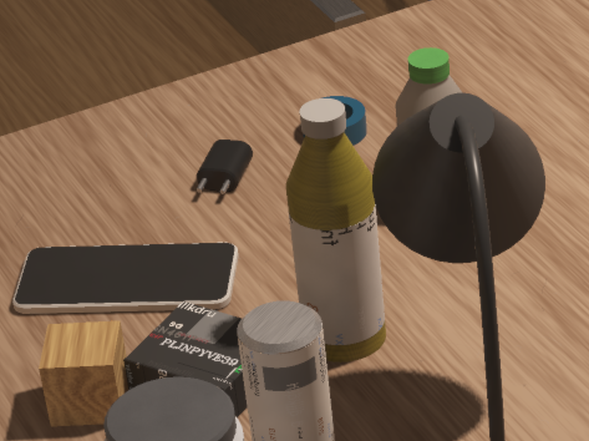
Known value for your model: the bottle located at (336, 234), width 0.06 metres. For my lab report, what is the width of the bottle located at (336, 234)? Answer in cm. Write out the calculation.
True size = 6.0 cm (from the question)
No estimate is needed, so the answer is 6.0 cm.
